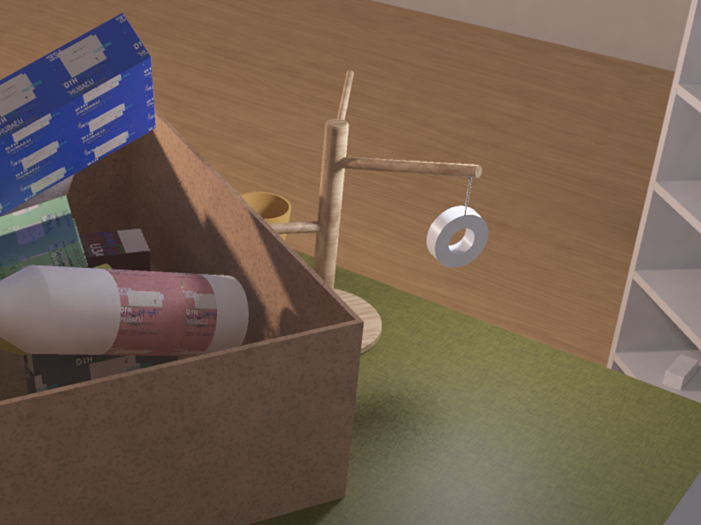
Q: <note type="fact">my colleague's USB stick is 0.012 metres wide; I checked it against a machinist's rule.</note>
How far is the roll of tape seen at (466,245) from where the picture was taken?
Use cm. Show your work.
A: Real size ≈ 6.6 cm
Endpoints: (435, 258), (478, 215)
Apparent size = √((478 − 435)² + (258 − 215)²) = 61 px
Focal length ≈ 1380 px
Distance from the camera = focal length × real size / apparent size = 1380 × 6.6 / 61 = 149.3 cm
